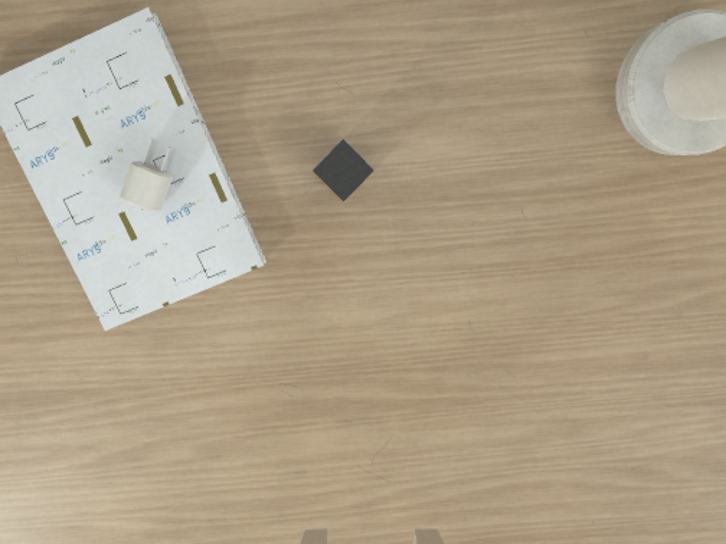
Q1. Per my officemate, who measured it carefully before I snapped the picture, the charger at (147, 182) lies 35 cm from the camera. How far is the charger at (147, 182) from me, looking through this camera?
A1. 35 cm

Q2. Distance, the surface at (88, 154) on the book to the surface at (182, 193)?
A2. 6.5 cm

